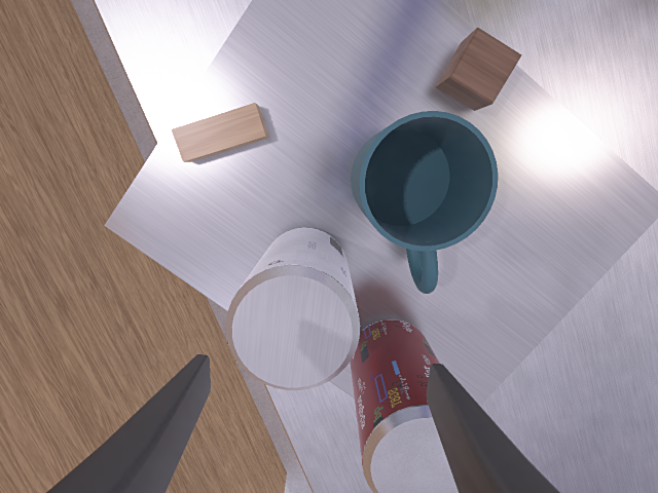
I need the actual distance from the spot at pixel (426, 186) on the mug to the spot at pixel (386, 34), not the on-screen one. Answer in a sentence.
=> From the spot at pixel (426, 186) on the mug to the spot at pixel (386, 34) it is 11.1 centimeters.
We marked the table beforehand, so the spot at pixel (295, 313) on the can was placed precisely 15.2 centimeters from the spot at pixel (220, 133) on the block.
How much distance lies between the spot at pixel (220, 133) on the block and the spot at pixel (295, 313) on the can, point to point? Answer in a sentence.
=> The spot at pixel (220, 133) on the block and the spot at pixel (295, 313) on the can are 15.2 centimeters apart.
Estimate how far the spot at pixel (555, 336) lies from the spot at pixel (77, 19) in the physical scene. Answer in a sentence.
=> A string stretched from the spot at pixel (77, 19) to the spot at pixel (555, 336) would measure 123.2 centimeters.
